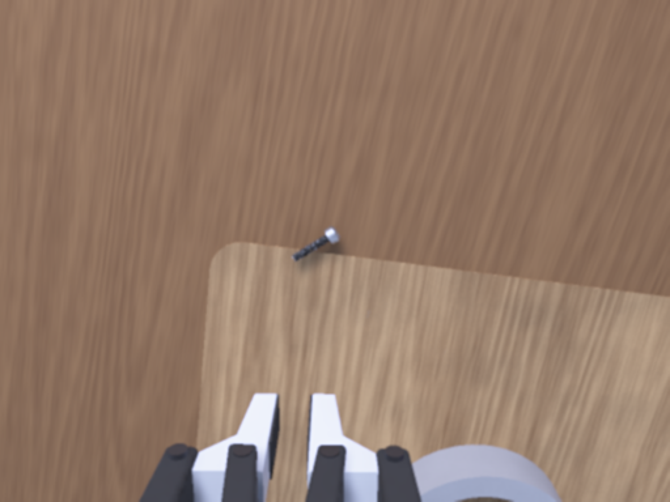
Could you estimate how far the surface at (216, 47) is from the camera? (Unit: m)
about 0.233 m
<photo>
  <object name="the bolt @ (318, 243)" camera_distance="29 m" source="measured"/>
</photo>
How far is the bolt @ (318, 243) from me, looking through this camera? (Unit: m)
It looks closer to 0.251 m, so I'd double-check that 29 m.
